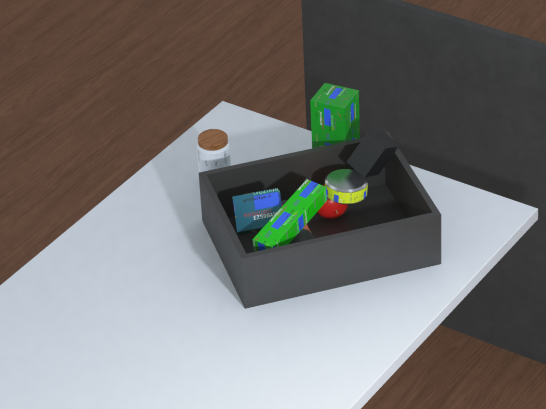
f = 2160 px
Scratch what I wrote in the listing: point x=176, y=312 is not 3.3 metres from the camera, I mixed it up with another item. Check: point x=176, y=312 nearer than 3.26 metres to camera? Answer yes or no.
no
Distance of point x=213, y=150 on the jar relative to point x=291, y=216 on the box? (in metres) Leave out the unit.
0.3
